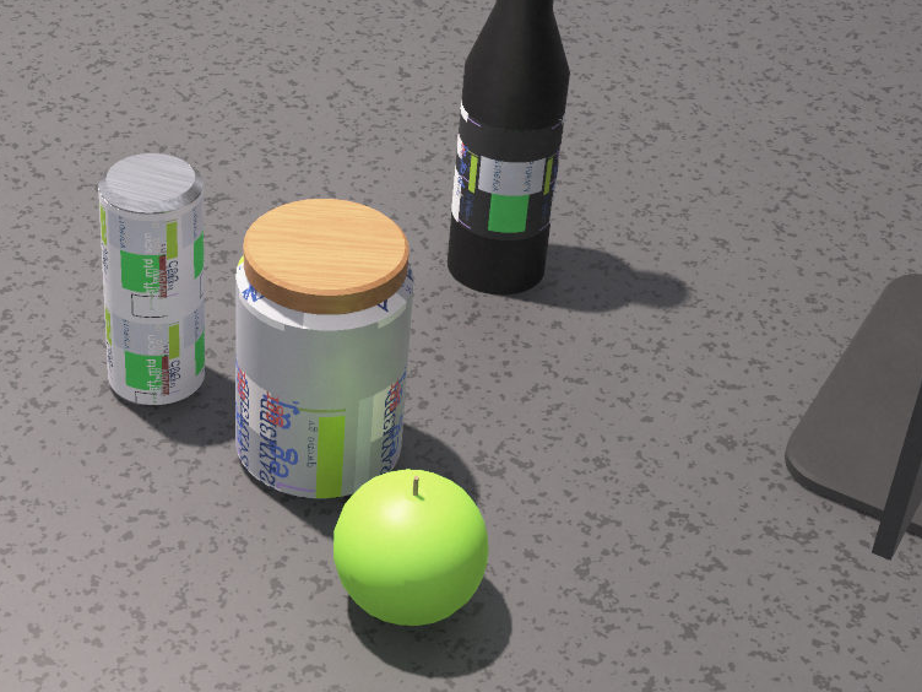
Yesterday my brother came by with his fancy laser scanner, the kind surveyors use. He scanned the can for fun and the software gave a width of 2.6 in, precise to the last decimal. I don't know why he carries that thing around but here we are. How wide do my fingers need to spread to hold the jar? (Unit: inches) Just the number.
4.2
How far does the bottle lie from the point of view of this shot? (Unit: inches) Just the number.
48.2
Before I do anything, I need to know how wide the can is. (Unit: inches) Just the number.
2.6
